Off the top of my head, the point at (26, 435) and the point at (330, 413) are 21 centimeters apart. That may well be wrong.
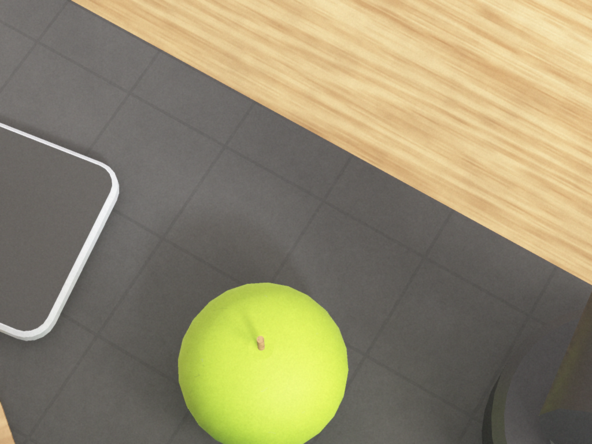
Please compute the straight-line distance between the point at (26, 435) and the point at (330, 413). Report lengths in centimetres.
12 centimeters.
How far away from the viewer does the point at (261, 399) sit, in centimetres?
46.1 centimeters.
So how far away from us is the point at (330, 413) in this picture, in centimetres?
47.8 centimeters.
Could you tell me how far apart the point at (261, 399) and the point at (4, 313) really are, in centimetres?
11.7 centimeters.
